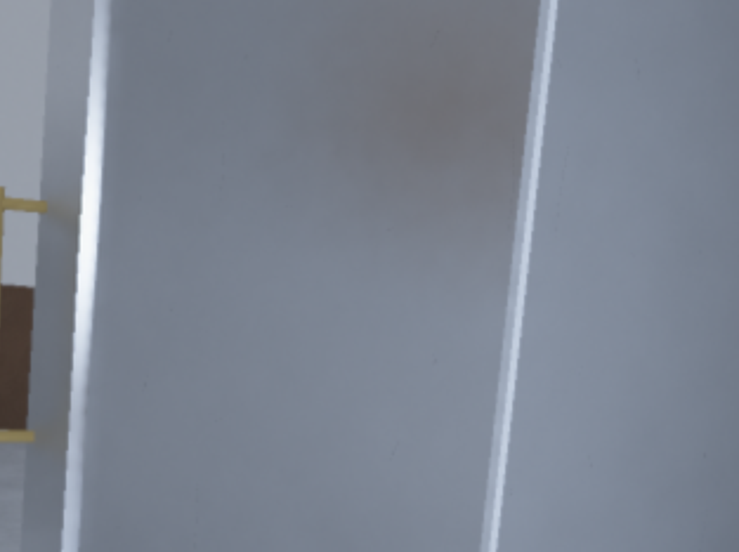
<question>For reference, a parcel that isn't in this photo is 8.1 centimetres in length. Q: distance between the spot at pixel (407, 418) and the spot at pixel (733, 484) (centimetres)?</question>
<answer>24.5</answer>
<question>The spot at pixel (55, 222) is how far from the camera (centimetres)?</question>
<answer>75</answer>
